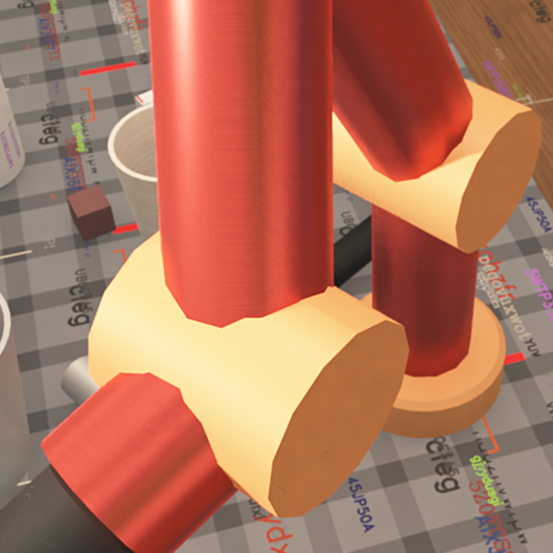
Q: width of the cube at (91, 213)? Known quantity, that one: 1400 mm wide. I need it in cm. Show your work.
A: 1400 mm can't be right, so I'll go by the picture.
Distance from the camera ≈ 77.6 cm
Opposite edges: (73, 219), (111, 206)
Size in the image = √((111 - 73)² + (219 - 206)²) = 40 px
Focal length ≈ 1140 px
True size = distance from the camera × size in the image / focal length = 77.6 × 40 / 1140 = 2.7 cm
